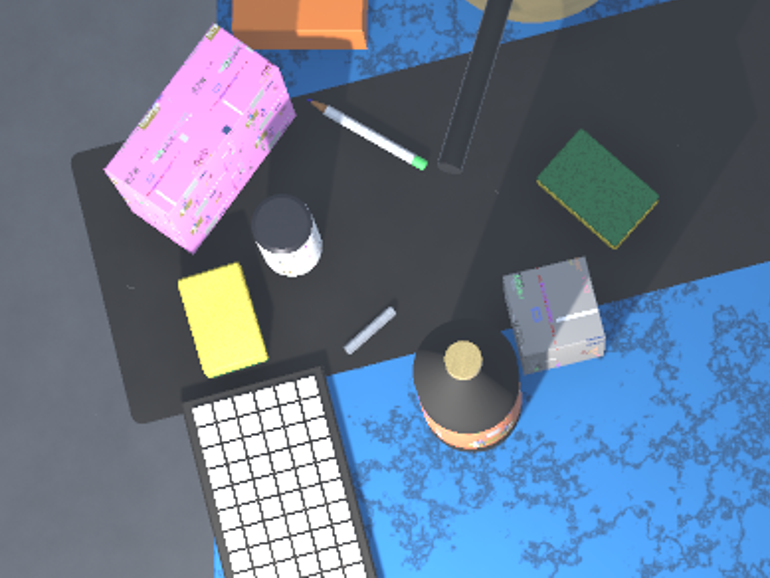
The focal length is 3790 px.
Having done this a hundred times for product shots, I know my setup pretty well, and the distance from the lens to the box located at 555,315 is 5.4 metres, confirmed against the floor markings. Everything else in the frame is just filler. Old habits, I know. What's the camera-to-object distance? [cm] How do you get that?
Distance ≈ 540.0 cm (from the question)
There's nothing to calculate: the depth is 540.0 cm.
